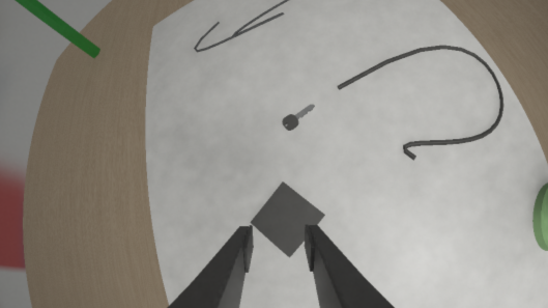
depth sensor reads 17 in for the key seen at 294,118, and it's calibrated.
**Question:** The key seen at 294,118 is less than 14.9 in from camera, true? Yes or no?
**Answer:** No

